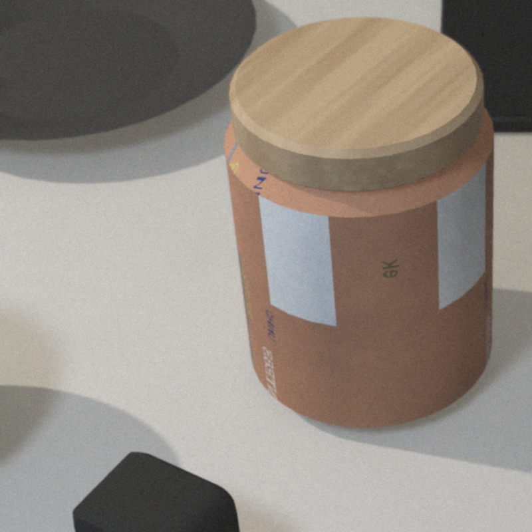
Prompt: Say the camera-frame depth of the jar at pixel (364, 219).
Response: ~0.434 metres

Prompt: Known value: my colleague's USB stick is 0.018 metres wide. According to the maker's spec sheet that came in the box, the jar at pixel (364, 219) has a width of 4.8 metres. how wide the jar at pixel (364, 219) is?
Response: That 4.8 metres doesn't fit this picture. I'd estimate 0.079 metres.

